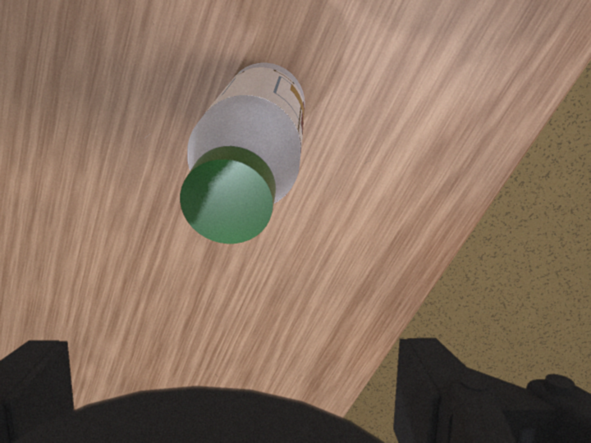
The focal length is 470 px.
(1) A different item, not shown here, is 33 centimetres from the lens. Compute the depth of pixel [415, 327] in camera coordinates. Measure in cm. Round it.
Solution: About 124 centimetres
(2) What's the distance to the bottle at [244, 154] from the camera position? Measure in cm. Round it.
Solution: About 15 centimetres
